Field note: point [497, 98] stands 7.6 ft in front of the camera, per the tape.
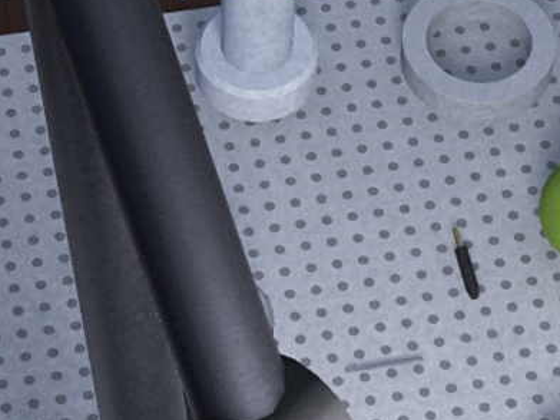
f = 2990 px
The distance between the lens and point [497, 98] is 7.6 ft.
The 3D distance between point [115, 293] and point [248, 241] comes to 1.9 ft.
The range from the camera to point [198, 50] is 7.6 ft.
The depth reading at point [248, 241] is 7.4 ft.
